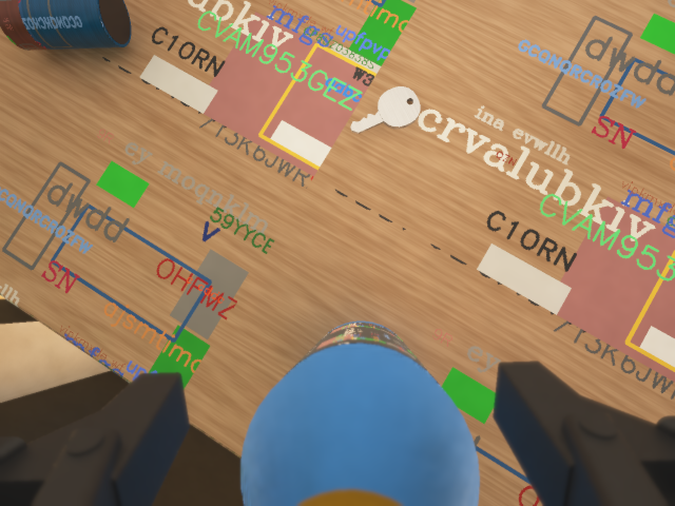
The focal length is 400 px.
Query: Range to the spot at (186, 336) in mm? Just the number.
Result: 230
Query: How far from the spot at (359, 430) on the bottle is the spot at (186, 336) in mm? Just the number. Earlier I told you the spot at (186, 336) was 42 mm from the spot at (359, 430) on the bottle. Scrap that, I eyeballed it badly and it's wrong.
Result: 180
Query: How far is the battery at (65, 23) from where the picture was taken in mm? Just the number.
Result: 225
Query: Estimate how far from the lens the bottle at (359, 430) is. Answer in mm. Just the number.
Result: 75
